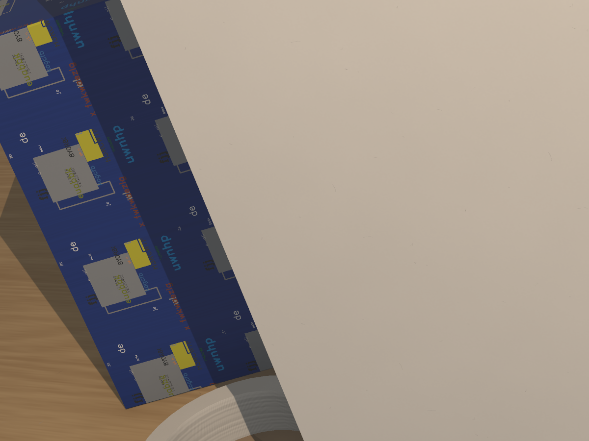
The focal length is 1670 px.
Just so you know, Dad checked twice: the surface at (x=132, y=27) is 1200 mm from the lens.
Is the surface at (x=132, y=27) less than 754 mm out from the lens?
Nope.
